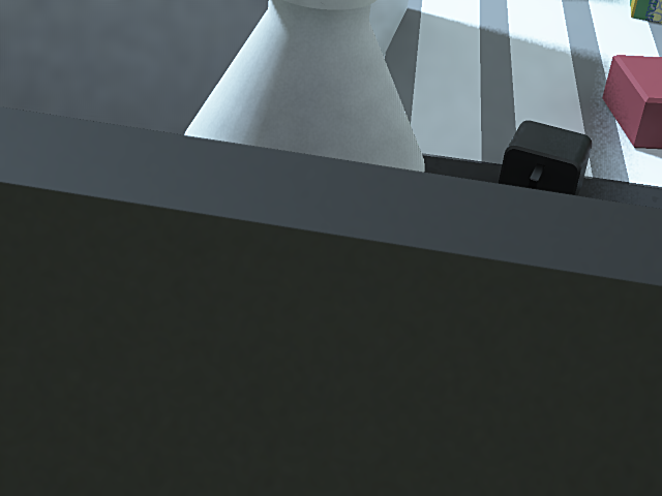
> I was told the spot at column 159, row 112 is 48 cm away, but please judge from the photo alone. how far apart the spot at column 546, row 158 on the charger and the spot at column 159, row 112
around 18.7 cm
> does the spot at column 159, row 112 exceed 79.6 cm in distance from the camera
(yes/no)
no
